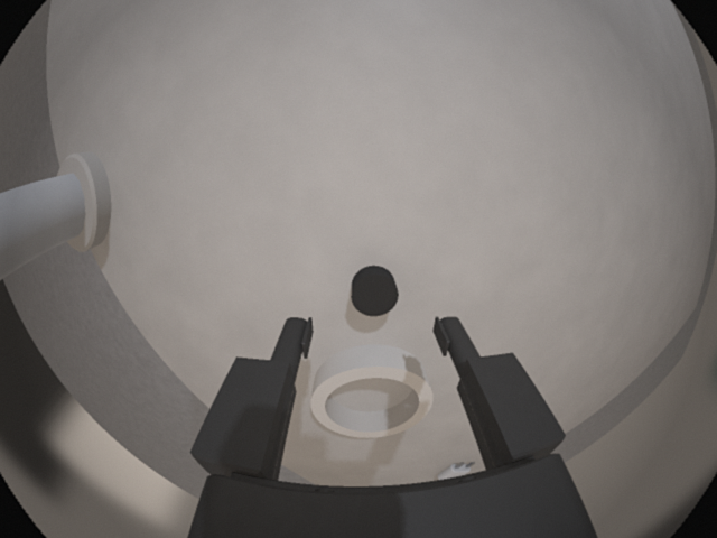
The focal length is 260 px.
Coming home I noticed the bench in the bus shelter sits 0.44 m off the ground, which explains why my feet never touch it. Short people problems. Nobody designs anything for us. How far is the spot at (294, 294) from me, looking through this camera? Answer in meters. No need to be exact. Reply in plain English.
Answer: 0.17 m or so.
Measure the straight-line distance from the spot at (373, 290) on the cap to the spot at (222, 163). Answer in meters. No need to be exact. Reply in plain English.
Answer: I get 0.12 m.
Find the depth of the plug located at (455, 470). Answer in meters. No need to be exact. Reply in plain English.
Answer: Roughly 0.27 m from the viewpoint.
